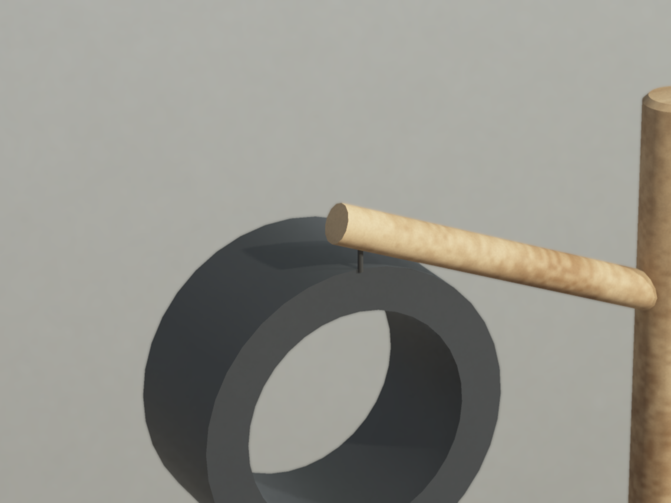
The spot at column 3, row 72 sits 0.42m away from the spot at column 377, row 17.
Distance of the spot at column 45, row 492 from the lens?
around 3.18m
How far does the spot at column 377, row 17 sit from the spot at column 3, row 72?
0.42m
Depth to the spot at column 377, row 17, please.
around 3.06m
